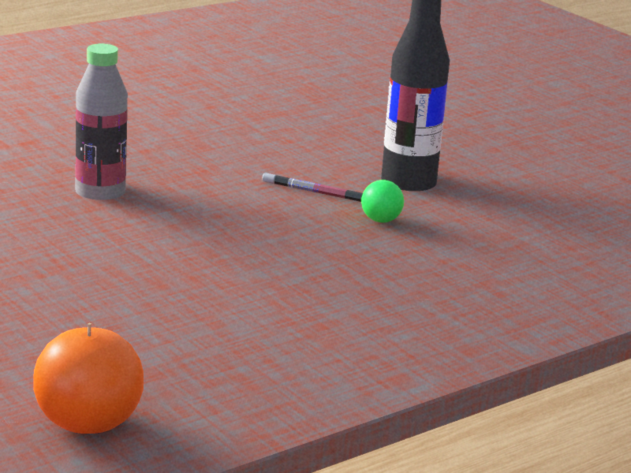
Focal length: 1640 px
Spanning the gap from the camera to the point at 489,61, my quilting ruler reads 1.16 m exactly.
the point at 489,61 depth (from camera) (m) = 1.16
